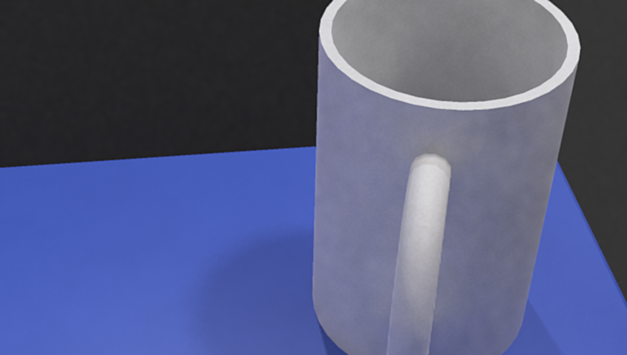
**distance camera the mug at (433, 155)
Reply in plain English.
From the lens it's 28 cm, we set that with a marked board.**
Depth: 28 cm.

